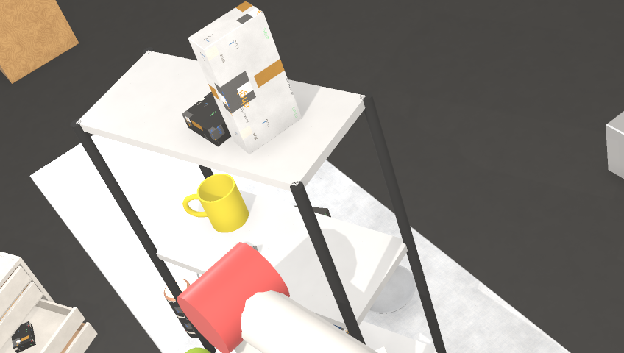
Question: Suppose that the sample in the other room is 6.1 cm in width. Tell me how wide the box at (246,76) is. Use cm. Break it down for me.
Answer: Distance ≈ 116.4 cm
Edge pixels: (212, 93), (281, 62)
Span in the image = √((281 − 212)² + (93 − 62)²) = 76 px
Focal length ≈ 910 px
Physical span = distance × span in the image / focal length = 116.4 × 76 / 910 = 9.7 cm
